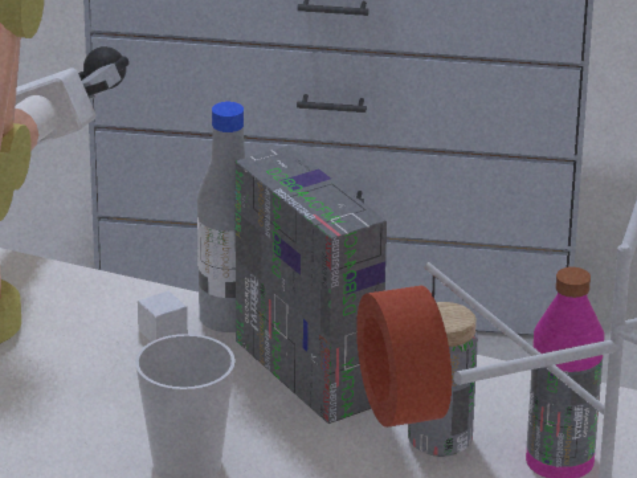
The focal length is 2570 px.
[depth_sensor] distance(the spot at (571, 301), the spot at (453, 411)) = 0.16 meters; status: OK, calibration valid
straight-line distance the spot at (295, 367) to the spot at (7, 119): 0.38 meters
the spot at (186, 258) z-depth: 4.16 meters
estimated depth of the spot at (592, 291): 4.28 meters
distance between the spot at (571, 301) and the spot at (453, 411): 0.16 meters
